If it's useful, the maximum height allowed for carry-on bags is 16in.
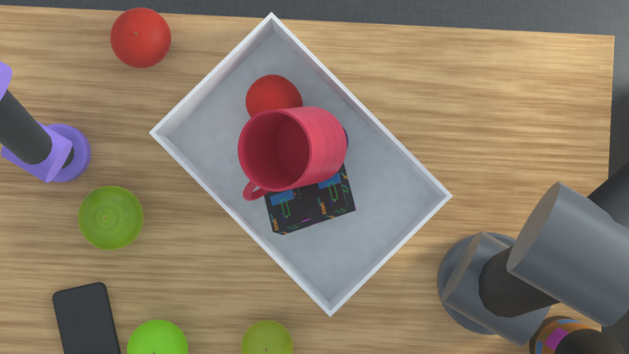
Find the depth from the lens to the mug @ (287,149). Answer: 55.9in
